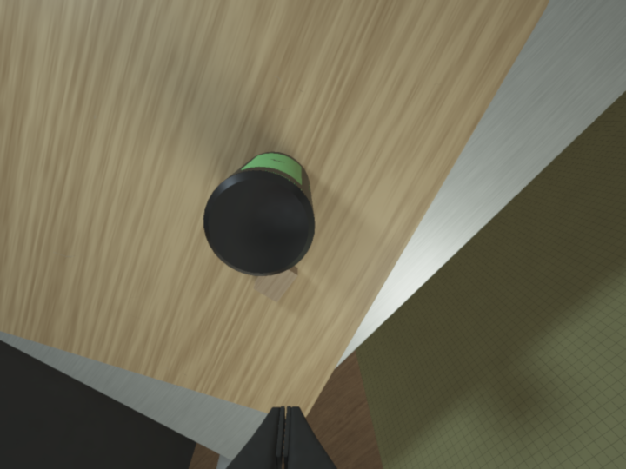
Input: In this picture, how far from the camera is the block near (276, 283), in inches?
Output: 12.5 inches
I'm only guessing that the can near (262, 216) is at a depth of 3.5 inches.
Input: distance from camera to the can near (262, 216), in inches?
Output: 7.3 inches
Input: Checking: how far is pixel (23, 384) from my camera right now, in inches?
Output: 19.7 inches
